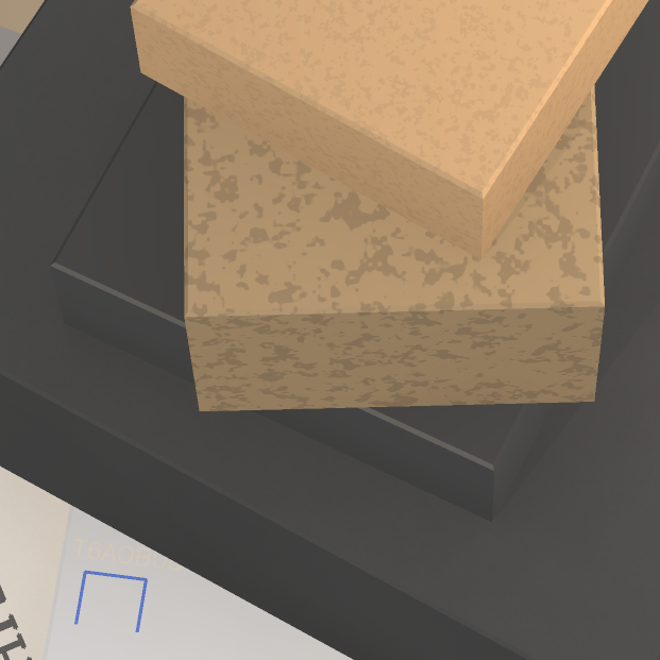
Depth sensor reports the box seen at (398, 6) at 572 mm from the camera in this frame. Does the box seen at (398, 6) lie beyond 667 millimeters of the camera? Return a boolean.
False

